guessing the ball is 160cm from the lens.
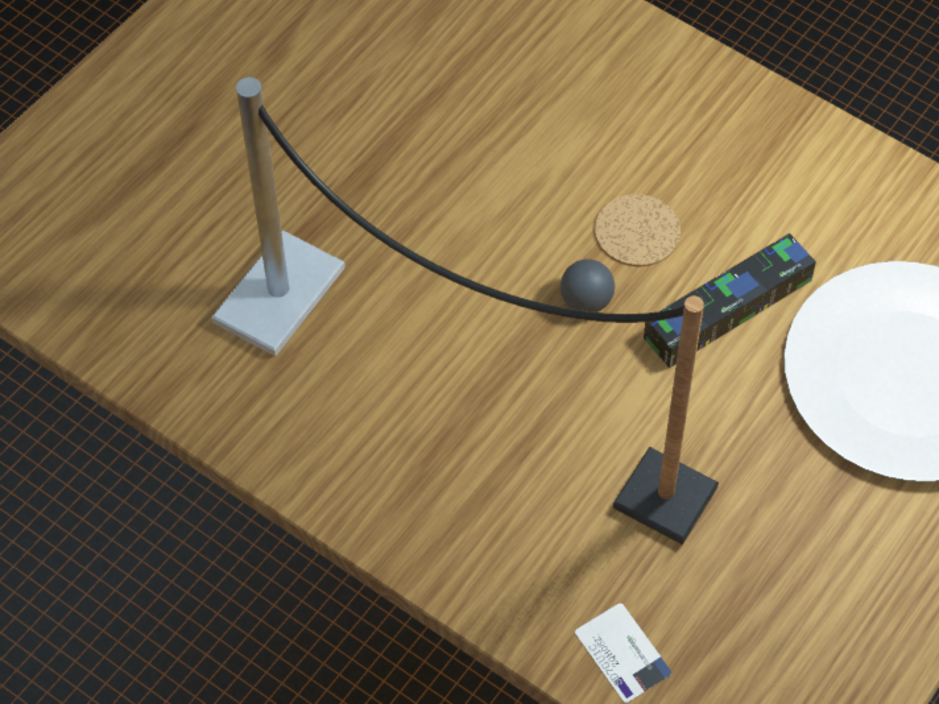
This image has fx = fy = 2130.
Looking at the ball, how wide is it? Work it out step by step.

Distance ~ 218.0 cm
Edges: (561, 285), (613, 285)
Apparent size = 613 - 561 = 52 px
True size = distance * apparent size / focal length = 218.0 * 52 / 2130 = 5.3 cm
